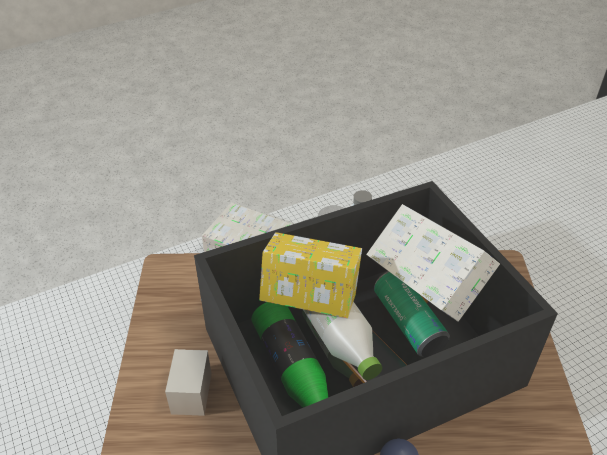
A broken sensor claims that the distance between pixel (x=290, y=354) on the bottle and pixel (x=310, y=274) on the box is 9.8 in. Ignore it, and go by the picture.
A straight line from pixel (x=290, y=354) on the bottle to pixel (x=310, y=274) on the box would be 5.4 in long.
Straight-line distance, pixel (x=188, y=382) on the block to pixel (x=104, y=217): 56.7 in.
